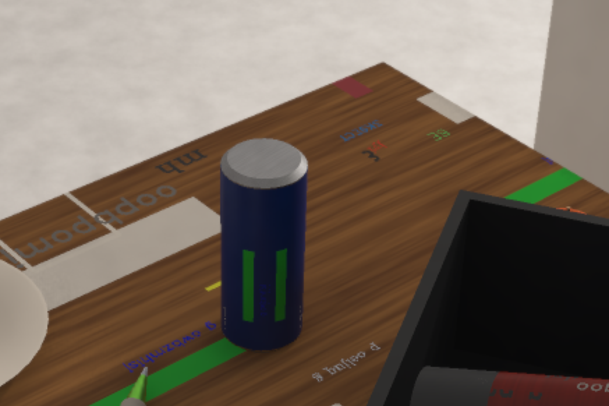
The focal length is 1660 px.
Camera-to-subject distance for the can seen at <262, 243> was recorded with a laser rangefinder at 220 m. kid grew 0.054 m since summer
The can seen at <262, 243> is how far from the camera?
About 1.01 m, going by the photo. Is 220 m a typo?
